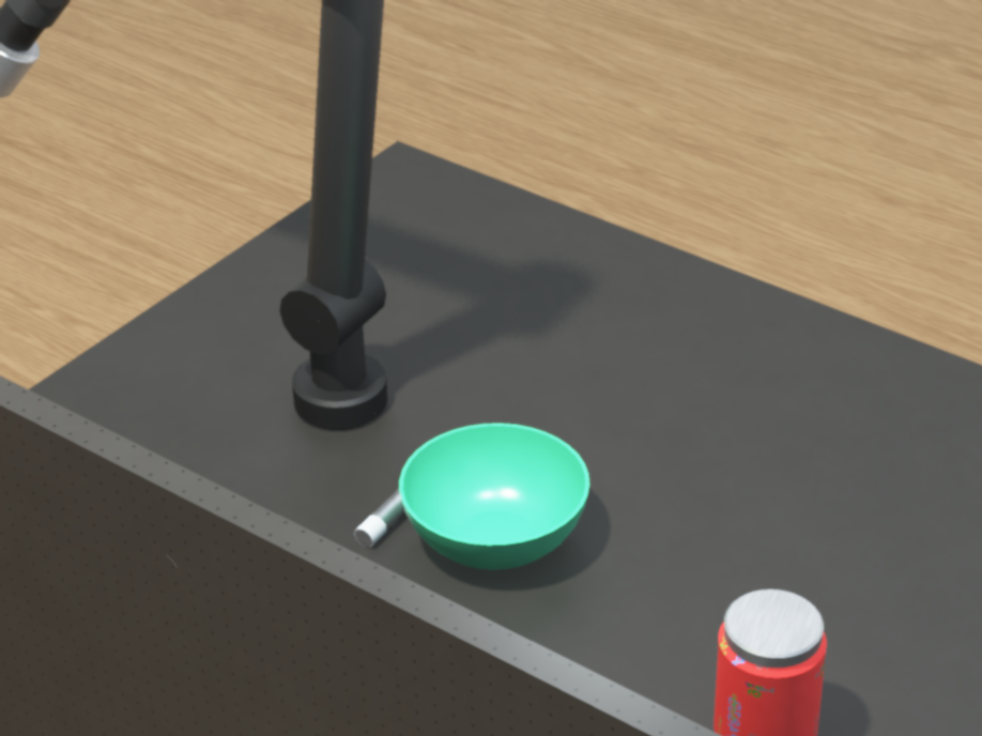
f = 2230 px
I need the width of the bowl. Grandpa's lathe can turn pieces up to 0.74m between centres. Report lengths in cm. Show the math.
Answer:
Depth ≈ 201.7 cm
Opposite edges: (401, 496), (586, 496)
Apparent size = 586 - 401 = 185 px
Physical size = depth * apparent size / focal length = 201.7 * 185 / 2230 = 16.7 cm
